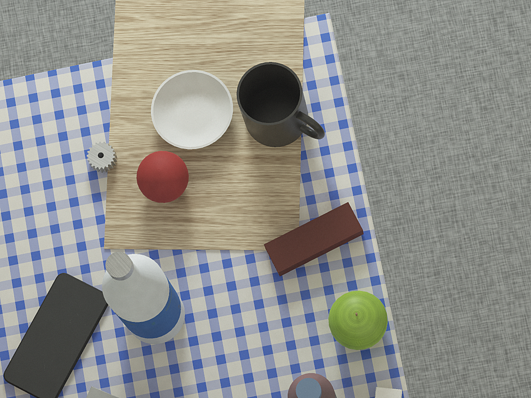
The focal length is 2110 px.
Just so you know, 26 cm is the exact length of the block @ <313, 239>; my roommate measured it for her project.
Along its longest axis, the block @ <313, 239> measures 26 cm.
